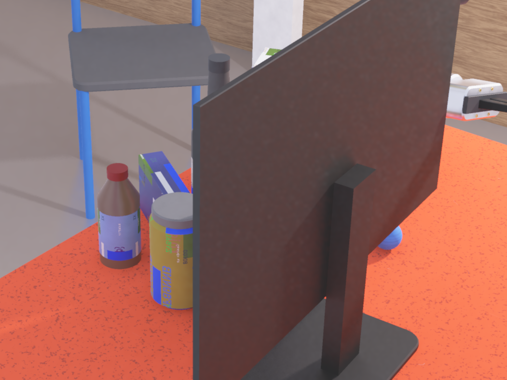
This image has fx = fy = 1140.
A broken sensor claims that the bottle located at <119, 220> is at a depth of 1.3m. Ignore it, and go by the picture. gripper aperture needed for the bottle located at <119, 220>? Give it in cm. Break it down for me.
Distance from the camera ≈ 160.8 cm
Opposite edges: (97, 216), (140, 215)
Apparent size = sqrt((140 - 97)^2 + (216 - 215)^2) = 43 px
Physical size = distance from the camera * apparent size / focal length = 160.8 * 43 / 1140 = 6.1 cm
